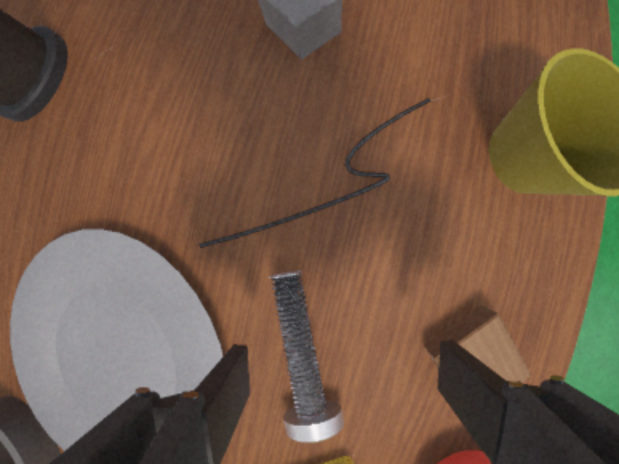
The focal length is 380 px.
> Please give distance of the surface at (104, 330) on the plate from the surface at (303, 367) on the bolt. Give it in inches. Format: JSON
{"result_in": 6.1}
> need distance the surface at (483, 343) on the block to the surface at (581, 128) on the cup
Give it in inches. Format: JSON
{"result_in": 6}
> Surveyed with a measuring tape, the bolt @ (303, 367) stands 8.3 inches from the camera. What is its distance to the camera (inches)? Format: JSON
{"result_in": 8.3}
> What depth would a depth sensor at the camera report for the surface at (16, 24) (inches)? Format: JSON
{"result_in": 7.9}
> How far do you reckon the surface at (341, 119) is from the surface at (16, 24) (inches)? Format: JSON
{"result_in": 10.3}
